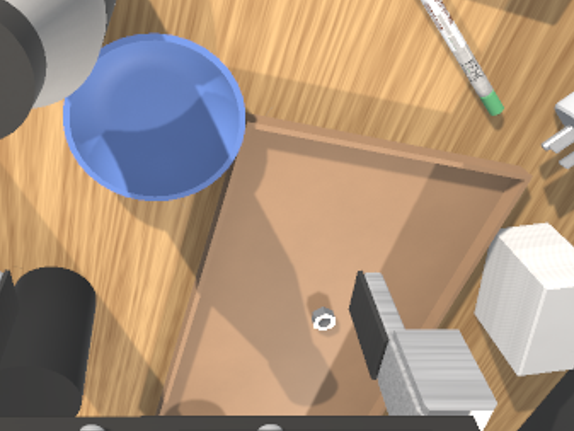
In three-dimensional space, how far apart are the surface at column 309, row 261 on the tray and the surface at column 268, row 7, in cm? The direct distance between the surface at column 309, row 261 on the tray and the surface at column 268, row 7 works out to 15 cm.
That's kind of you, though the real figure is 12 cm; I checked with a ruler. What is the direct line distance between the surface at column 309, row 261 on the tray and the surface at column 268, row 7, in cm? Between the surface at column 309, row 261 on the tray and the surface at column 268, row 7, the distance is 12 cm.
